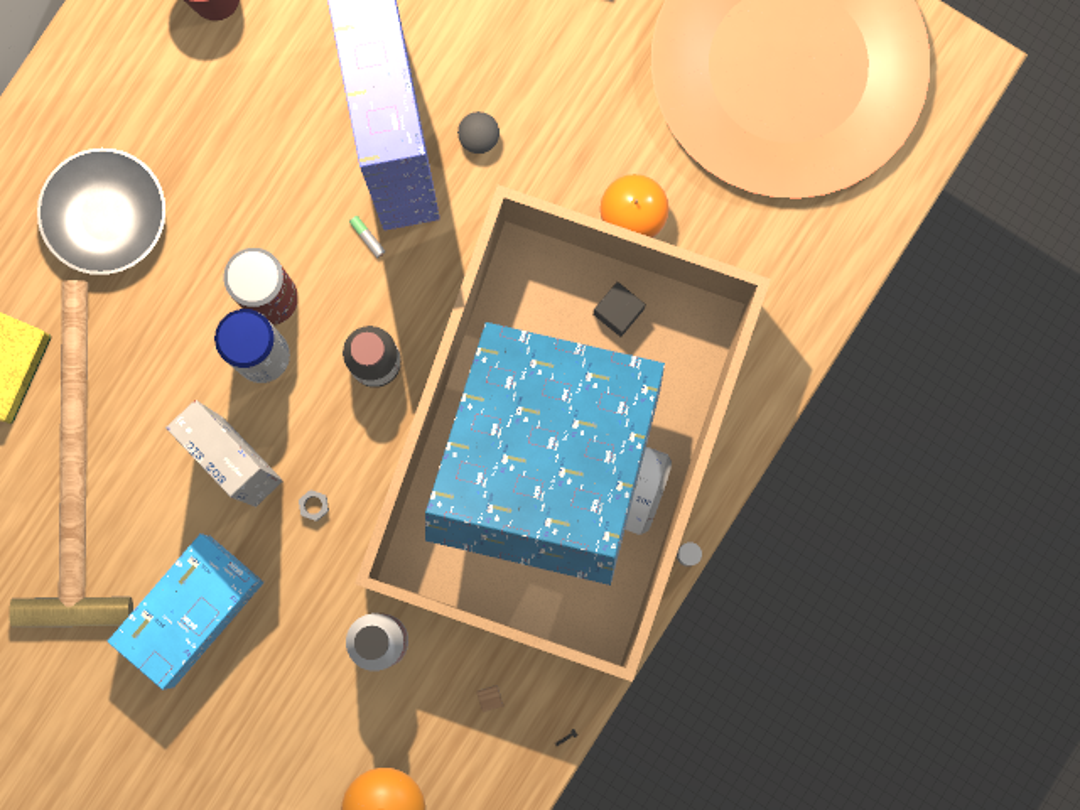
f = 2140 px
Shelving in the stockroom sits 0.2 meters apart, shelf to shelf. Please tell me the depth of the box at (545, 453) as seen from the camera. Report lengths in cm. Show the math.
Physical span ~ 16.8 cm
Edge pixels: (453, 429), (638, 475)
Apparent span = sqrt((638 - 453)**2 + (475 - 429)**2) = 191 px
Distance = focal length * physical span / apparent span = 2140 * 16.8 / 191 = 188.2 cm
